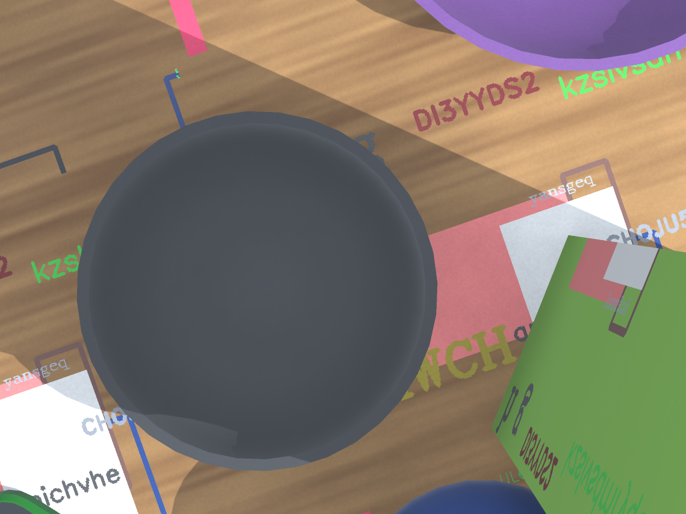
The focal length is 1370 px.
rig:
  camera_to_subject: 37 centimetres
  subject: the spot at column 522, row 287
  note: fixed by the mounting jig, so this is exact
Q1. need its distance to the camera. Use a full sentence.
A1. The range from the camera to the spot at column 522, row 287 is 37 centimetres.

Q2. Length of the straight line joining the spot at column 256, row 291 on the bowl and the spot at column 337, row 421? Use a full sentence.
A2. In the real scene, the spot at column 256, row 291 on the bowl and the spot at column 337, row 421 are separated by 4.3 centimetres, point to point.

